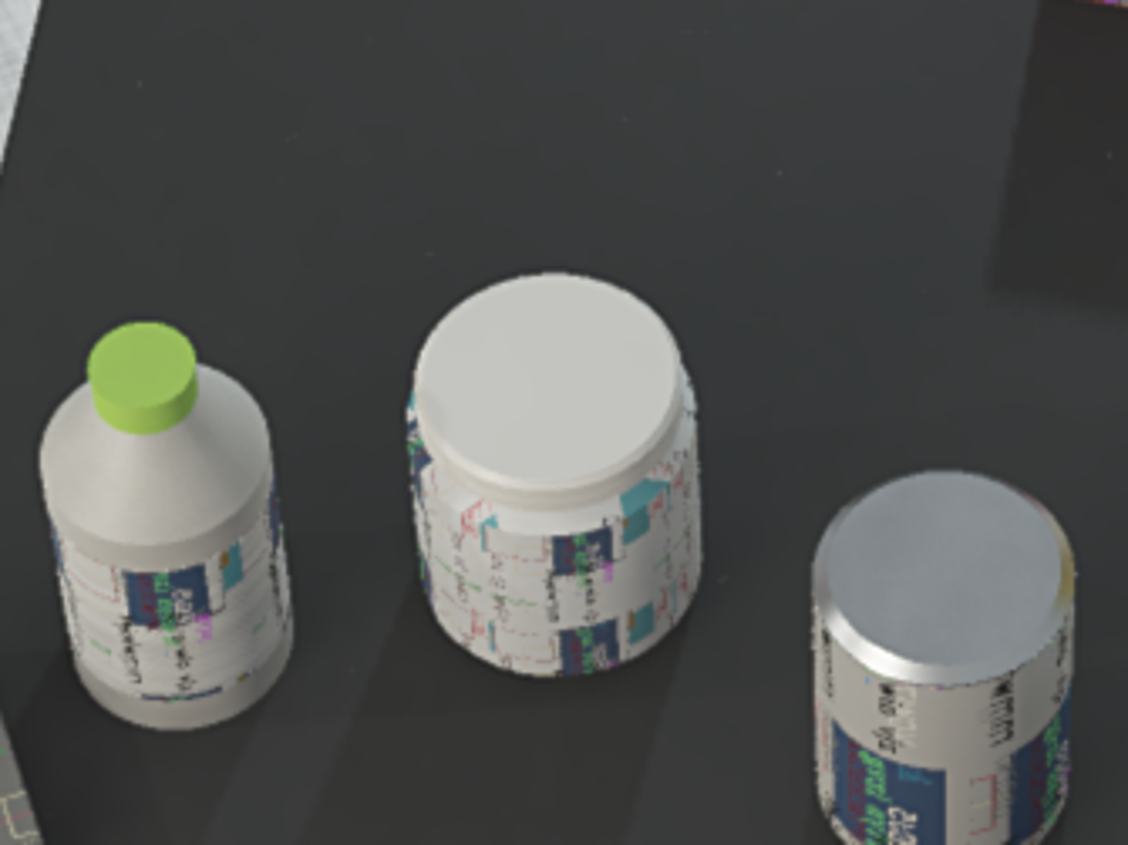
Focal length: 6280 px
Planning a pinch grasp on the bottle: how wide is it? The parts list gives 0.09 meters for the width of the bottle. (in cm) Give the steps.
Actual size = 9.0 cm (as stated)
Answer: 9.0 cm
